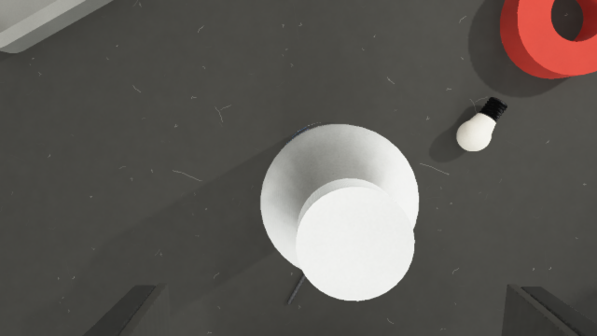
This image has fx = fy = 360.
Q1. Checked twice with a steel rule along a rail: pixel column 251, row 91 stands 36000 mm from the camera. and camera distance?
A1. 36000 mm can't be right. It looks like about 234 mm.

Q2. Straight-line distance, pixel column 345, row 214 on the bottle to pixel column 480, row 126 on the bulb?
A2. 162 mm

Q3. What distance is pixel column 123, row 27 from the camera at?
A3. 230 mm

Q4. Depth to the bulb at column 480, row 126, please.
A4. 216 mm

